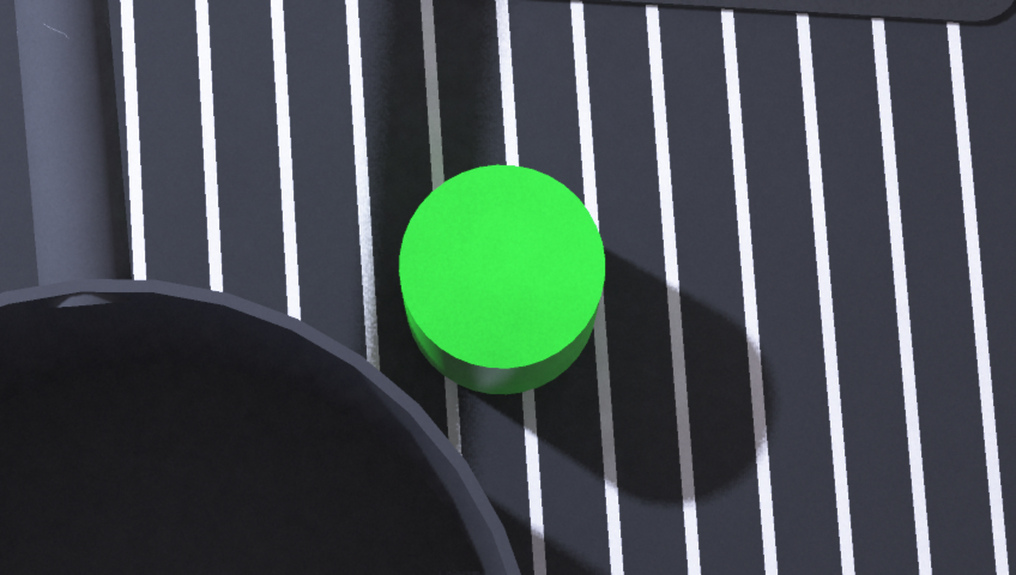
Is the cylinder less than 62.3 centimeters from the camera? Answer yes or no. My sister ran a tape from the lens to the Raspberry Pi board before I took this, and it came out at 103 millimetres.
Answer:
No.
